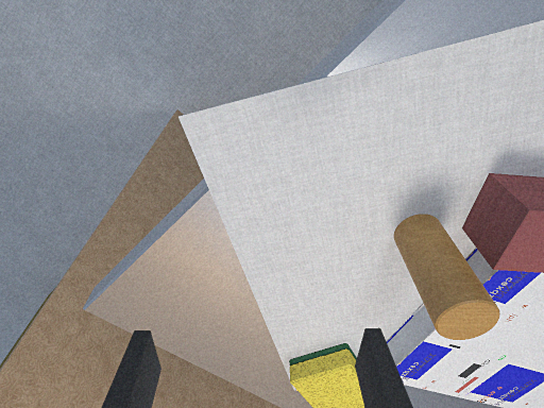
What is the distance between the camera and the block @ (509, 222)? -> About 8.3 in from the camera.
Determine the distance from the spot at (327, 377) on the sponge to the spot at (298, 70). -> About 37.8 in.
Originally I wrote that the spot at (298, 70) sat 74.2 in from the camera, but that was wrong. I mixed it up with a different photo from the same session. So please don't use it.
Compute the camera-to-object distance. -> That's 42.9 in.
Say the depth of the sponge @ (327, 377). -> Maybe 12.9 in.
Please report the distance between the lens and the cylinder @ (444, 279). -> Maybe 7.9 in.
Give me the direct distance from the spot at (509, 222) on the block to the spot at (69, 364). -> Close to 20.3 in.
